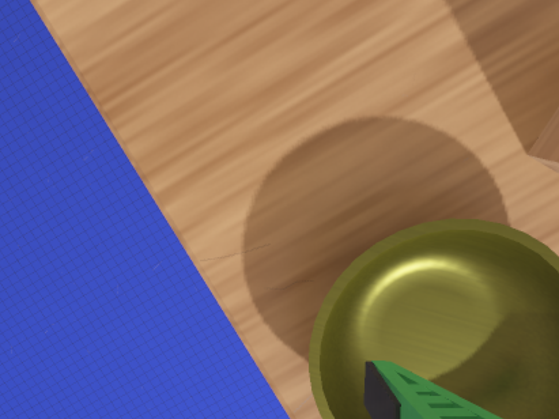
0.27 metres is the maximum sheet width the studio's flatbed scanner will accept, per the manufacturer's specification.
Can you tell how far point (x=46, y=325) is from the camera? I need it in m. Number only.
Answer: 1.107
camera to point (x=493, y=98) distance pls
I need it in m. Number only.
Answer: 0.19
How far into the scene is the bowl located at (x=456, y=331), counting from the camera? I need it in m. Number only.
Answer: 0.199
